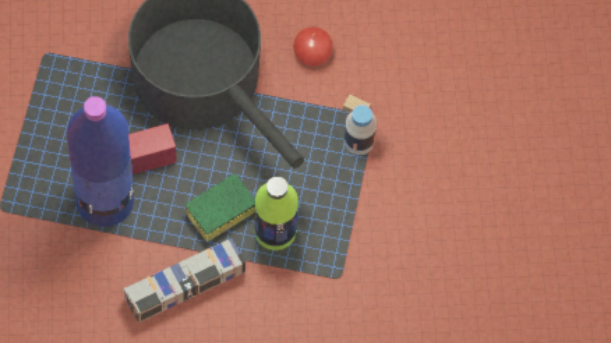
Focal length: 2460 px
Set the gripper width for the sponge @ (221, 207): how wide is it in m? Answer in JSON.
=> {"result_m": 0.07}
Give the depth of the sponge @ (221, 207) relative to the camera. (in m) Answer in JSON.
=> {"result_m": 3.64}
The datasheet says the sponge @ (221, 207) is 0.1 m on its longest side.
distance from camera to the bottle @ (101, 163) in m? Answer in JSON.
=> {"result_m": 3.66}
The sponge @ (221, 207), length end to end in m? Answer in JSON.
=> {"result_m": 0.1}
